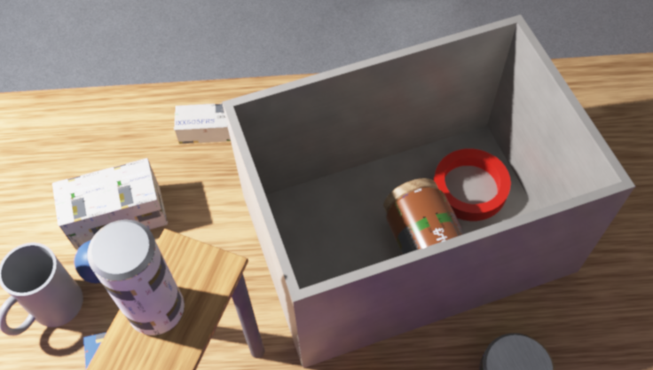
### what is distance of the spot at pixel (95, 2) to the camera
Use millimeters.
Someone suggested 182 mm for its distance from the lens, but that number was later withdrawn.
Roughly 2384 mm from the viewpoint.

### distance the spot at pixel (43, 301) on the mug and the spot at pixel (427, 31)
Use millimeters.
That's roughly 1670 mm.

